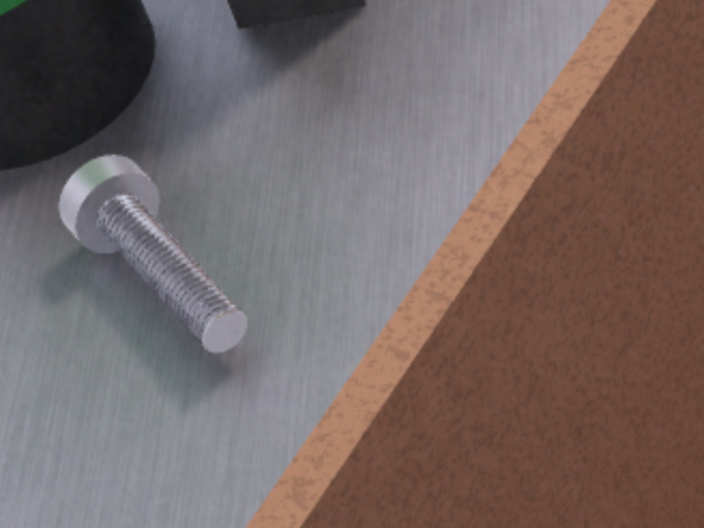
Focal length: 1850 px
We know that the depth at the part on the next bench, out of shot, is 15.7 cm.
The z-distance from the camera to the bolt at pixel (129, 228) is 36.5 cm.
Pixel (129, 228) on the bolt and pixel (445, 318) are 18.1 cm apart.
